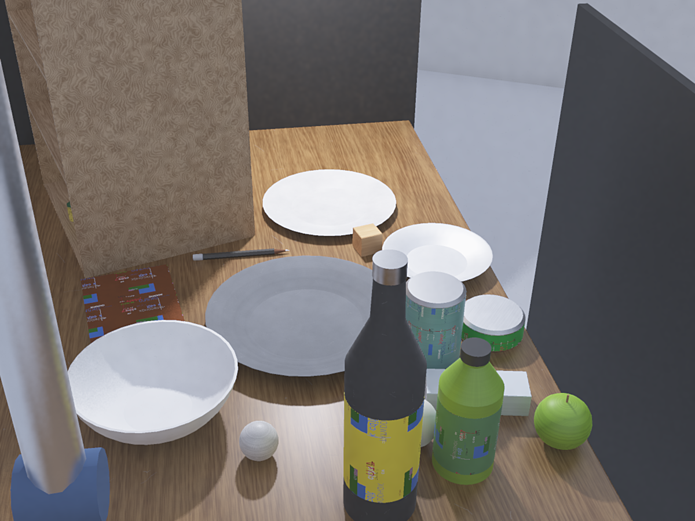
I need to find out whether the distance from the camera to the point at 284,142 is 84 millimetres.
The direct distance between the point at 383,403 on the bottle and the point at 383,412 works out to 11 millimetres.
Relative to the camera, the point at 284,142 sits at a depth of 1596 millimetres.
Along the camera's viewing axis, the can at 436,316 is 1001 millimetres out.
